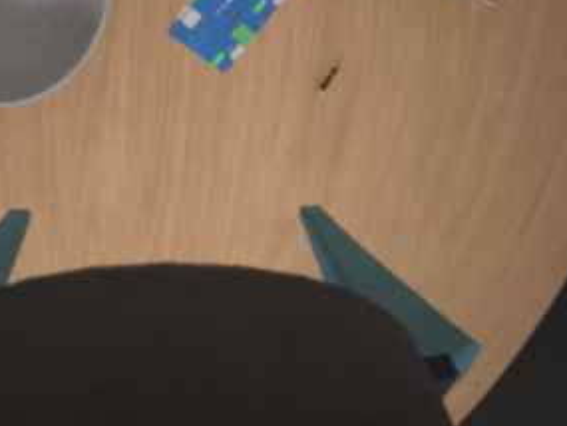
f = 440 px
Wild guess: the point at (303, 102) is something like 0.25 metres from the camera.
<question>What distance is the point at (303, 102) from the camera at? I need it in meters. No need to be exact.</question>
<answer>0.34</answer>
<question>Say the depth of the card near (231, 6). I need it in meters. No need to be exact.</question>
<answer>0.29</answer>
